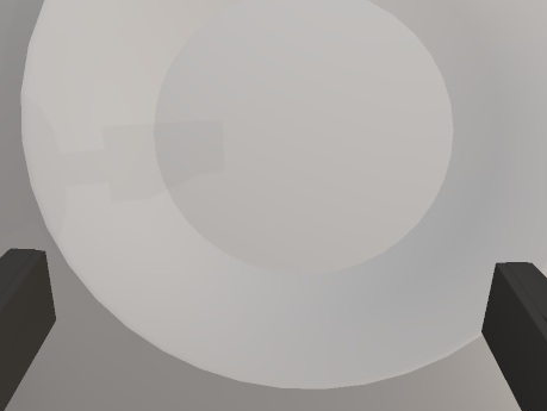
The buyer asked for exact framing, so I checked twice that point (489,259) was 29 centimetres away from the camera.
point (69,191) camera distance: 29 centimetres
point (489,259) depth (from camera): 29 centimetres
